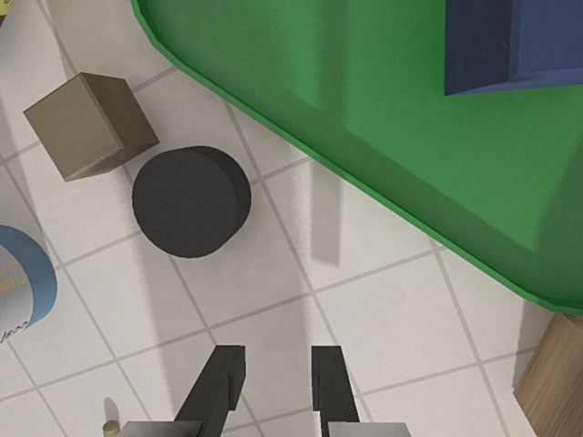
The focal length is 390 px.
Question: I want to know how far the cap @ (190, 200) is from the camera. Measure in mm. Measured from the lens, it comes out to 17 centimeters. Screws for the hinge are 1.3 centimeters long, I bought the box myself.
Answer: 170 mm

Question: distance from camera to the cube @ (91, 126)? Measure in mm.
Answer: 159 mm

